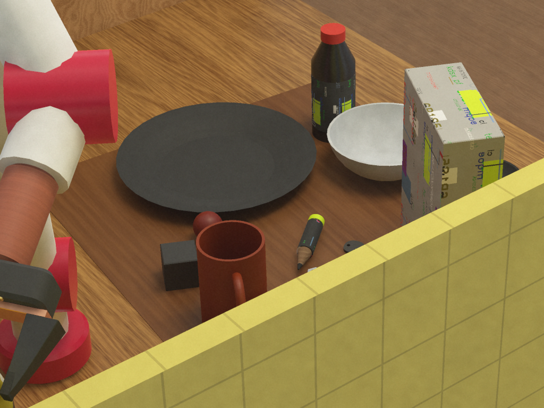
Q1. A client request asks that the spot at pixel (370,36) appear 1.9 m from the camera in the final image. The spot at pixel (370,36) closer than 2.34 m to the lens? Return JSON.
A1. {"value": false}

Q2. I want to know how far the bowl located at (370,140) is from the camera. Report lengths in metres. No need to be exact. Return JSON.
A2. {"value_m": 1.79}

